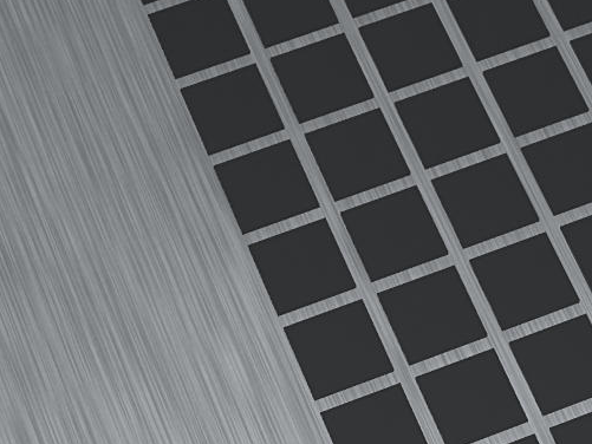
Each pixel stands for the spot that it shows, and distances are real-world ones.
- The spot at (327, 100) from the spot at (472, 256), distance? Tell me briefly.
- My estimate is 4.4 centimetres.
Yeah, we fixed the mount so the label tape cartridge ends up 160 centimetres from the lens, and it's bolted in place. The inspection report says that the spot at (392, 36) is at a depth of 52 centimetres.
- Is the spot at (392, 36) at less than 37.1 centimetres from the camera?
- no
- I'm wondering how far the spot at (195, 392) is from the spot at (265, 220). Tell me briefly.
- Straight line: 3.7 centimetres.
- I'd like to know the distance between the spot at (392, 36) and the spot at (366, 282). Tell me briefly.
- 5.4 centimetres
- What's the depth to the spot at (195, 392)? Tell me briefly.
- It's 48.6 centimetres away.
